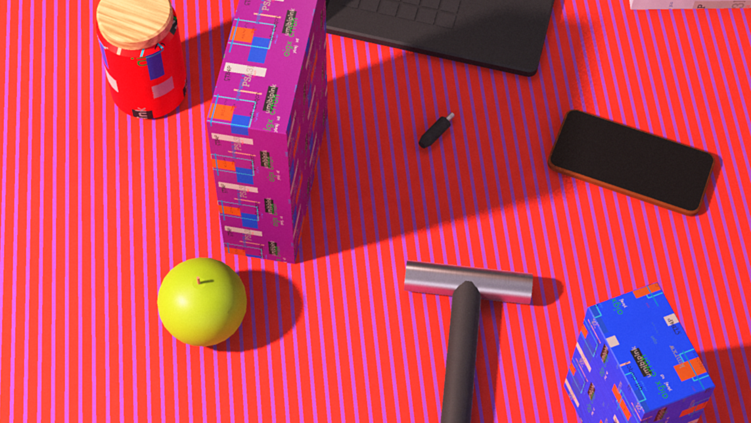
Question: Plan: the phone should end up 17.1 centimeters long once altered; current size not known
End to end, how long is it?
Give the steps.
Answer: Depth ≈ 140.9 cm
Edges: (556, 137), (707, 187)
Apparent size = √((707 − 556)² + (187 − 137)²) = 159 px
Focal length ≈ 1530 px
True size = depth × apparent size ÷ focal length = 140.9 × 159 ÷ 1530 = 14.6 cm
